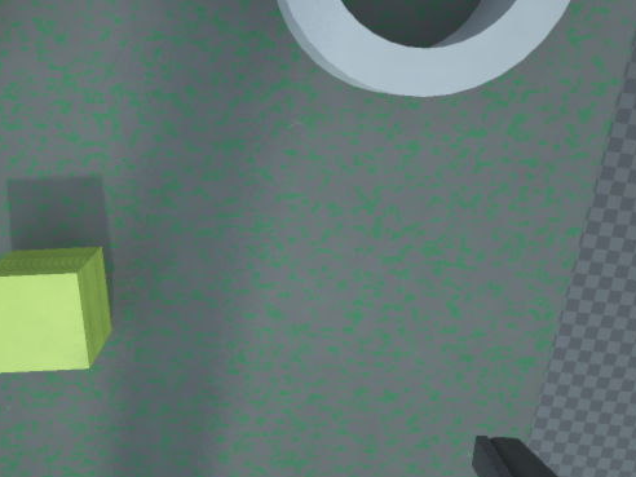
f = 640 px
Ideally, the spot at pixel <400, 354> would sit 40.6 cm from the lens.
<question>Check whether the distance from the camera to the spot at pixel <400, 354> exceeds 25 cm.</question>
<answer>yep</answer>
